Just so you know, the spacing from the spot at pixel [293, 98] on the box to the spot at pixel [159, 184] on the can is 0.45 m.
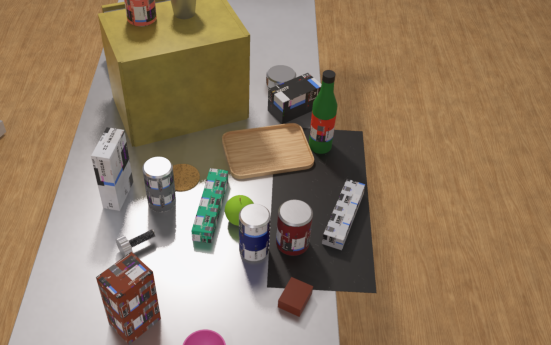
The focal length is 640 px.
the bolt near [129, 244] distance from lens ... 1.35 m
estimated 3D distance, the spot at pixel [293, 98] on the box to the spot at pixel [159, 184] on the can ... 0.45 m
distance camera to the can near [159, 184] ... 1.4 m
